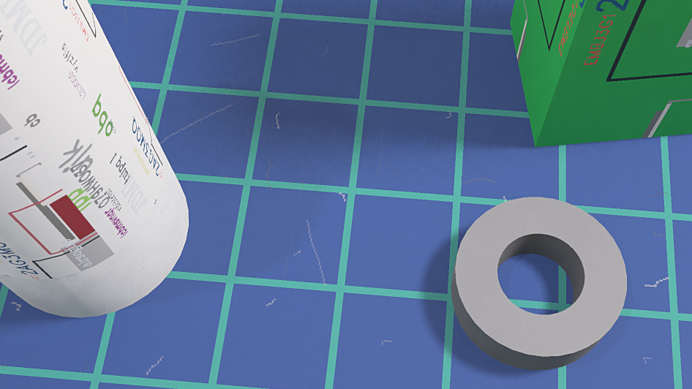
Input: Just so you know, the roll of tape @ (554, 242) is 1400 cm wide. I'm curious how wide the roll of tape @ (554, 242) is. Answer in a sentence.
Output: 1400 cm can't be right. It looks like about 6.2 cm.
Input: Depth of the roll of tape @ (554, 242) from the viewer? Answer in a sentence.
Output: I'd estimate 29.4 cm.
